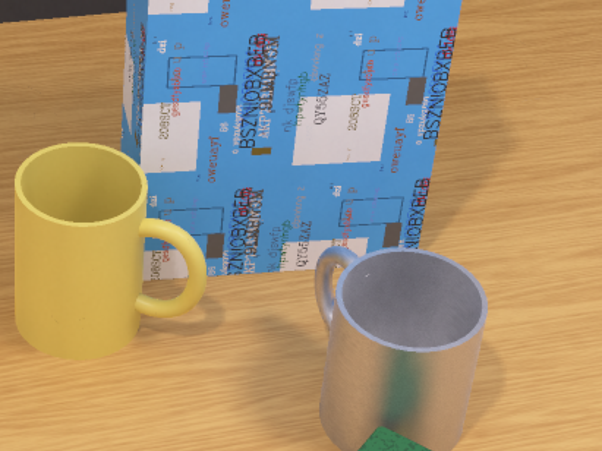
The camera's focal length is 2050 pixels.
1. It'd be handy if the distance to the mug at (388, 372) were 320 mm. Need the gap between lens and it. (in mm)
1027 millimeters
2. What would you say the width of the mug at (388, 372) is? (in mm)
78 millimeters
